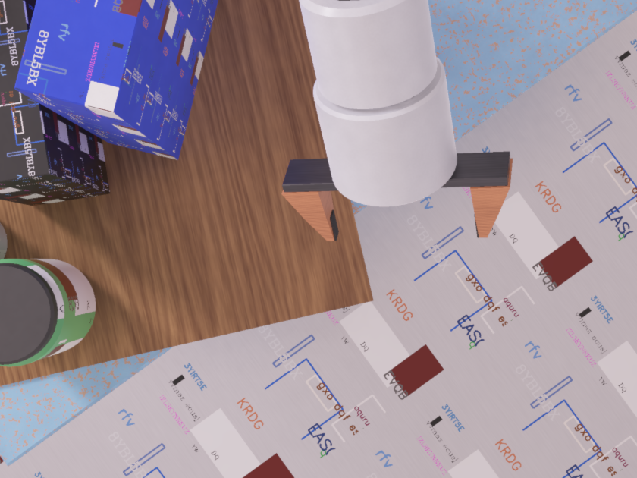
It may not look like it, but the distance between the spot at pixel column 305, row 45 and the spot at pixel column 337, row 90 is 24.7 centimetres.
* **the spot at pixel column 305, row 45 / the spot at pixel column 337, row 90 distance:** 24.7 centimetres.
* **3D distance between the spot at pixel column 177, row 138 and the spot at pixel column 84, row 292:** 9.8 centimetres.
